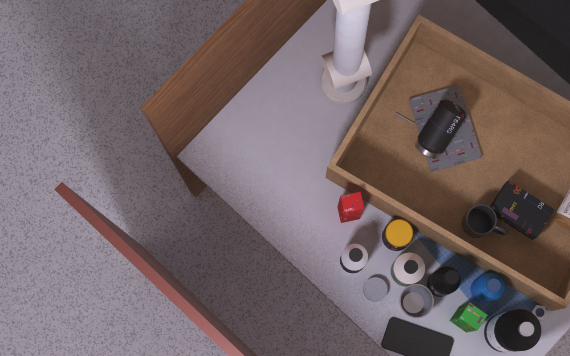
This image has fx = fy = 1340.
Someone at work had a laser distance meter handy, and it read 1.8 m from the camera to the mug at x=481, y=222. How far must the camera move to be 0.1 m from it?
Going by the figure you gave, it's 1.7 m.
